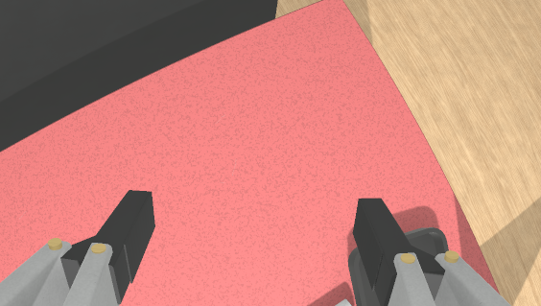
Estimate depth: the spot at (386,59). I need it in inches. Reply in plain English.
The depth of the spot at (386,59) is 54.9 in.
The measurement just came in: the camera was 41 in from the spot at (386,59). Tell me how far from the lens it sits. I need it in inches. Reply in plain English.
The depth of the spot at (386,59) is 41 in.
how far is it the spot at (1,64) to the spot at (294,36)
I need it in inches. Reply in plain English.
A string stretched from the spot at (1,64) to the spot at (294,36) would measure 13.1 in.
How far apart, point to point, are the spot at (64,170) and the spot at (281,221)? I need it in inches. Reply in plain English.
A straight line from the spot at (64,170) to the spot at (281,221) would be 7.8 in long.
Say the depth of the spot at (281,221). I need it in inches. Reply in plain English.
Relative to the camera, the spot at (281,221) sits at a depth of 12.9 in.
